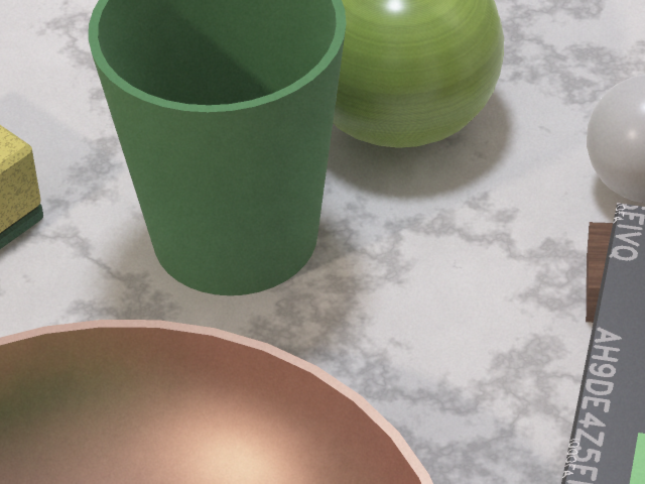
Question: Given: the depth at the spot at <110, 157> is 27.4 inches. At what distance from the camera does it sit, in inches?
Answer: 27.4

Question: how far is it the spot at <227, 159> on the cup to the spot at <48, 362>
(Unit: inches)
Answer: 2.8

